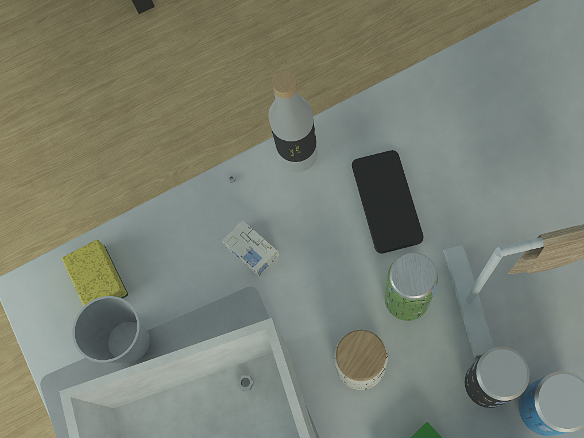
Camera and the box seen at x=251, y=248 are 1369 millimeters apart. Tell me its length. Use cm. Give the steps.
Distance = 136.9 cm (given)
Edges: (232, 231), (269, 264)
Size in the image = √((269 − 232)² + (264 − 231)²) = 50 px
Focal length ≈ 770 px
Actual size = distance × size in the image ÷ focal length = 136.9 × 50 ÷ 770 = 8.9 cm
